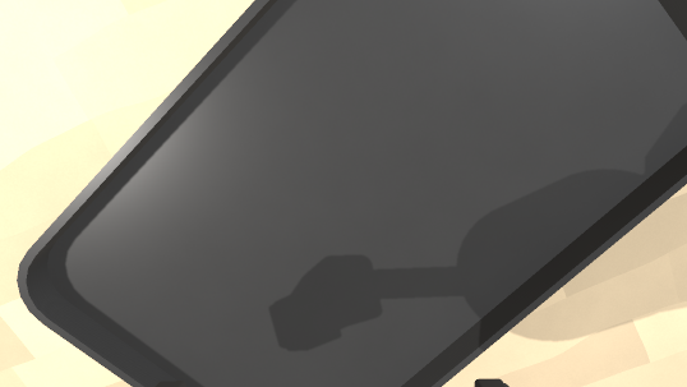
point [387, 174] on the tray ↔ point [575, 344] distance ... 12.1 cm.
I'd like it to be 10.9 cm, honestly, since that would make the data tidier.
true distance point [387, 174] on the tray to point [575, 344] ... 12.1 cm.
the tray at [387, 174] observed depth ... 18 cm.
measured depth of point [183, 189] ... 17.9 cm.
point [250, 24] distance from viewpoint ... 15.6 cm.
